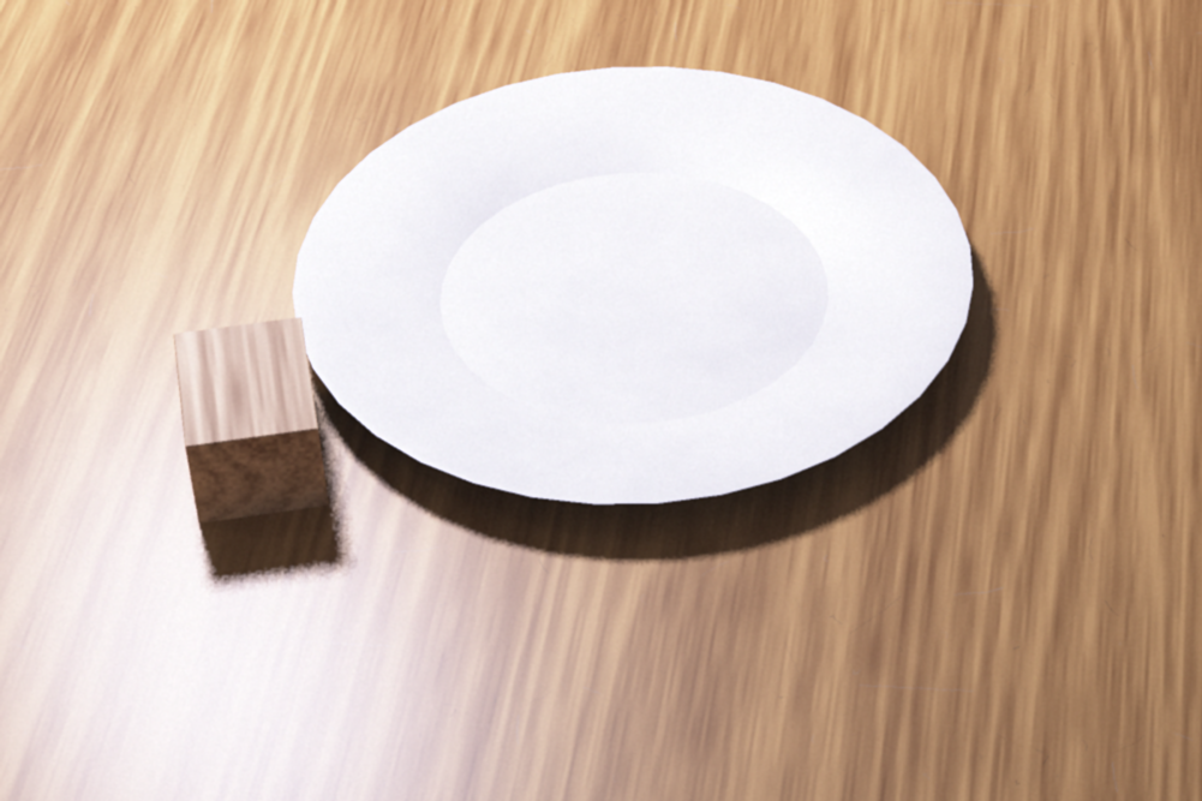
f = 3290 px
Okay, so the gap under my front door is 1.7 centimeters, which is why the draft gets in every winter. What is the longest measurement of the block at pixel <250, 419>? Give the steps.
Distance ≈ 115.5 cm
Endpoints: (235, 326), (262, 513)
Apparent size = sqrt((262 - 235)^2 + (513 - 326)^2) = 189 px
Actual size = distance * apparent size / focal length = 115.5 * 189 / 3290 = 6.6 cm
